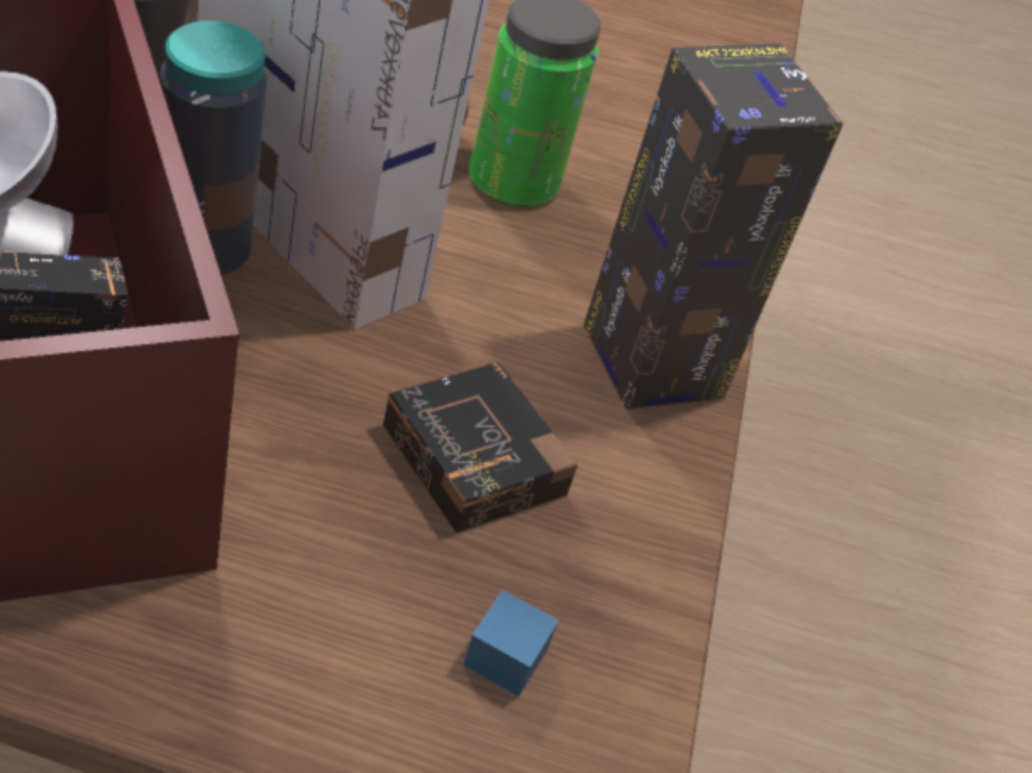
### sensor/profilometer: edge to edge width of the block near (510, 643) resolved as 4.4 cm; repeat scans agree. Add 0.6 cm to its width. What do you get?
It works out to 5 cm.

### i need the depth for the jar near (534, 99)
120.7 cm.

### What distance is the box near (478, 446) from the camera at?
Depth: 103.6 cm.

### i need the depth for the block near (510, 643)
The camera is 92.2 cm from the block near (510, 643).

